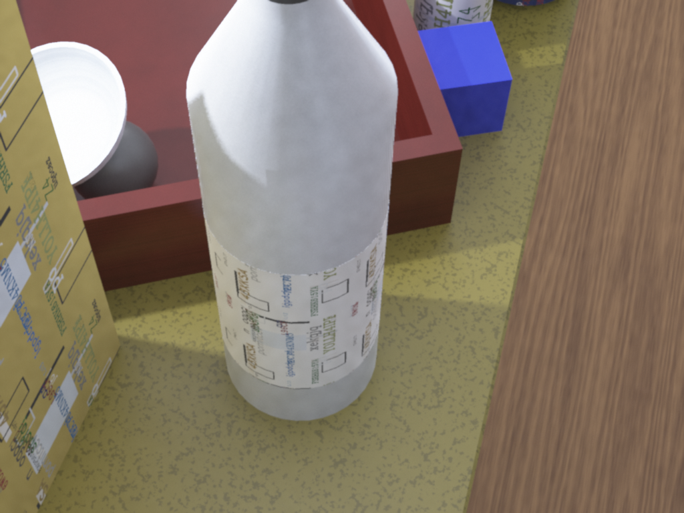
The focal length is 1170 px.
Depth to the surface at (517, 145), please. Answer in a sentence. Along the camera's viewing axis, the surface at (517, 145) is 76.8 cm out.
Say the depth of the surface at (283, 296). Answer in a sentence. In camera coordinates, the surface at (283, 296) has a depth of 54.5 cm.
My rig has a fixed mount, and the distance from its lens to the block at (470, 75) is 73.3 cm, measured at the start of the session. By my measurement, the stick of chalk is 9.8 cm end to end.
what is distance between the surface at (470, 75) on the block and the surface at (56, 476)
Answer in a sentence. From the surface at (470, 75) on the block to the surface at (56, 476) it is 34.5 cm.
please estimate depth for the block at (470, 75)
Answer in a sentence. The camera depth at the block at (470, 75) is 73.3 cm.
